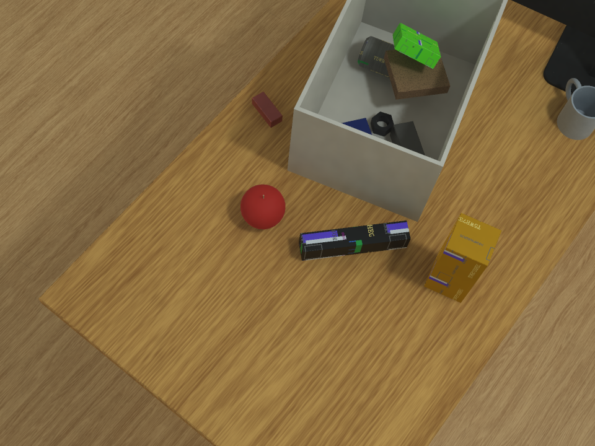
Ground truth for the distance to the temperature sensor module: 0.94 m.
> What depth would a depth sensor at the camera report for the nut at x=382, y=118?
Approximately 1.67 m.
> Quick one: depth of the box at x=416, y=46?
Approximately 1.57 m.
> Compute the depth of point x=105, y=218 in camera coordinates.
Approximately 2.44 m.
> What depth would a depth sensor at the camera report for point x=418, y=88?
Approximately 1.61 m.
